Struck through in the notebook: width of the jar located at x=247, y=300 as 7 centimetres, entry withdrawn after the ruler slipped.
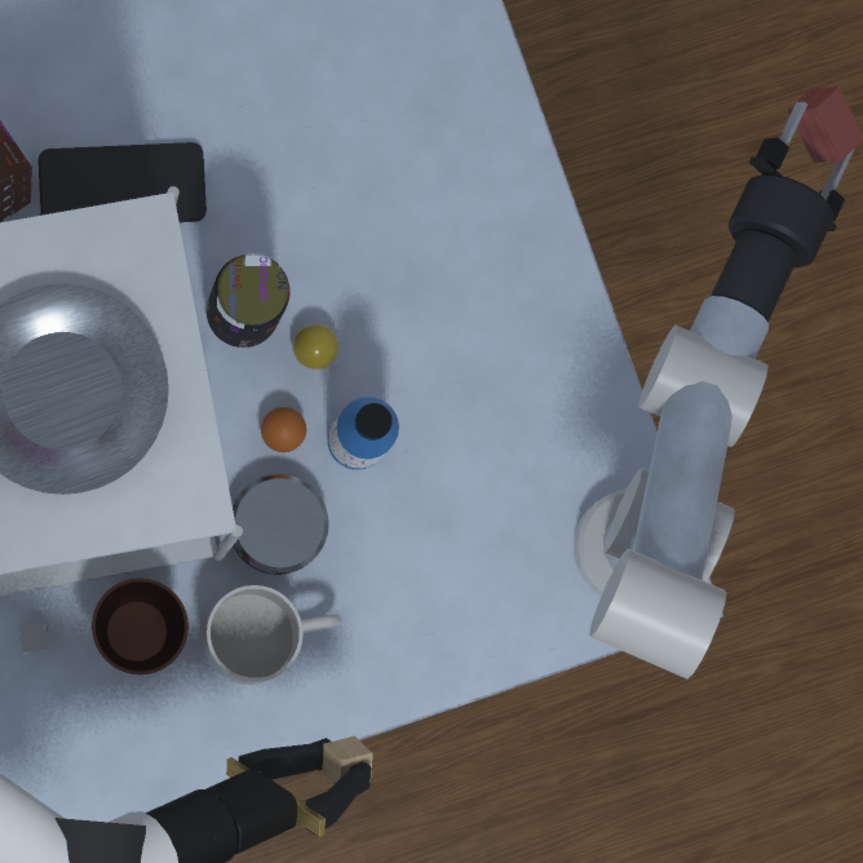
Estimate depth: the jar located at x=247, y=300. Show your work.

Real size ≈ 6.2 cm
Edge pixels: (214, 284), (280, 317)
Size in the image = sqrt((280 - 214)^2 + (317 - 284)^2) = 74 px
Focal length ≈ 3660 px
Depth = focal length * real size / size in the image = 3660 * 6.2 / 74 = 306.6 cm
